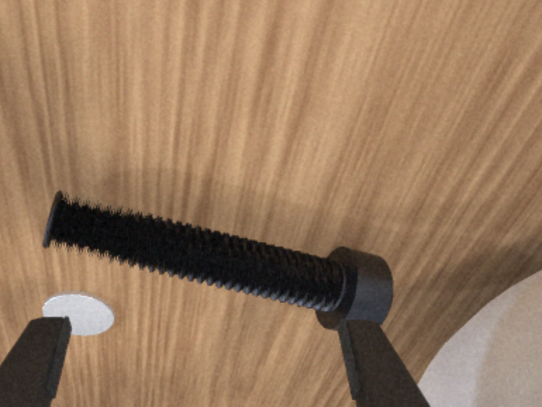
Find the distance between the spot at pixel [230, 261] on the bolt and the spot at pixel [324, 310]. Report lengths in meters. They're about 0.034 meters apart.
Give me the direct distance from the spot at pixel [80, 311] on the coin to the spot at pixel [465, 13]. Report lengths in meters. Straight line: 0.143 meters.
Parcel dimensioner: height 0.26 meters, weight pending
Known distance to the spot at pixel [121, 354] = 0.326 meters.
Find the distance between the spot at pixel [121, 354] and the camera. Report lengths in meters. That's 0.326 meters.
